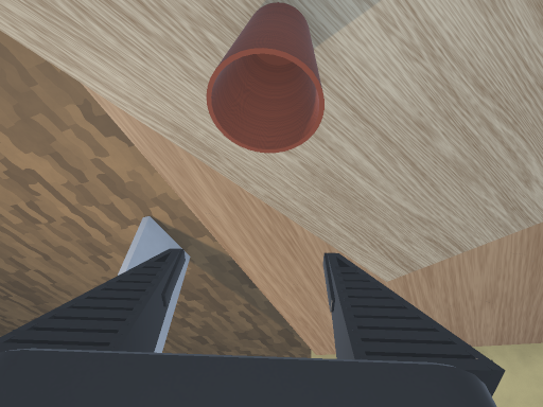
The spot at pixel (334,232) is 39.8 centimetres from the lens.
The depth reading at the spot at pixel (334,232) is 39.8 centimetres.
